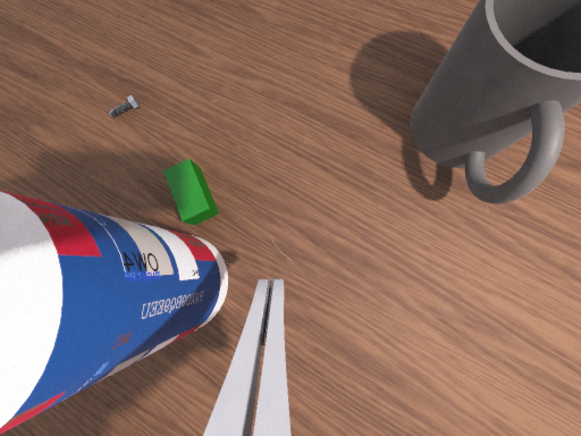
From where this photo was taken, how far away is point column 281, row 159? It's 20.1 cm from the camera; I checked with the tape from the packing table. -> 20.1 cm
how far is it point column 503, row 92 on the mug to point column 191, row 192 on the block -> 18 cm
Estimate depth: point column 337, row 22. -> 21.7 cm
